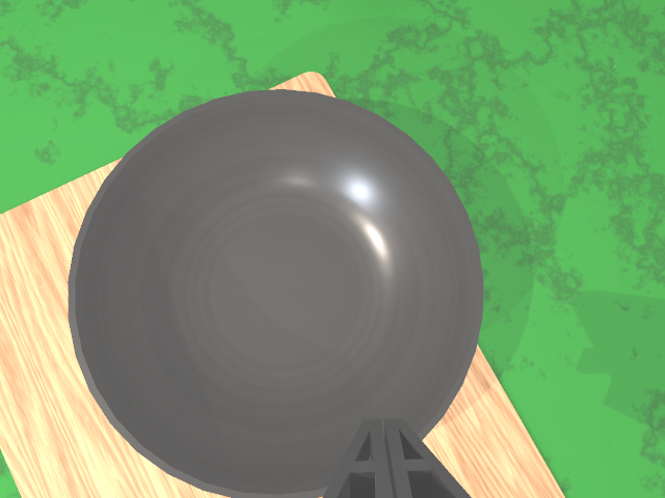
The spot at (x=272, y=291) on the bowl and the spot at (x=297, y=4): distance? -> It comes to 6.6 inches.
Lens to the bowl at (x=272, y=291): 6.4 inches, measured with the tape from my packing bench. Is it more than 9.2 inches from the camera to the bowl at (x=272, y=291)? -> No.
